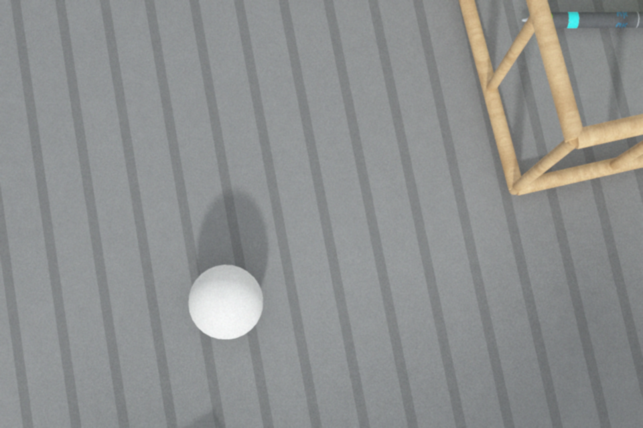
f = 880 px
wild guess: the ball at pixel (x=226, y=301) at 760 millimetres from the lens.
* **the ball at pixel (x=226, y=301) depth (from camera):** 396 millimetres
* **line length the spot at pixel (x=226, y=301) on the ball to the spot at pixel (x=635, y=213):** 208 millimetres
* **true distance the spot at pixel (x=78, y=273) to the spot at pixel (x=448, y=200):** 187 millimetres
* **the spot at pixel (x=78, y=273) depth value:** 434 millimetres
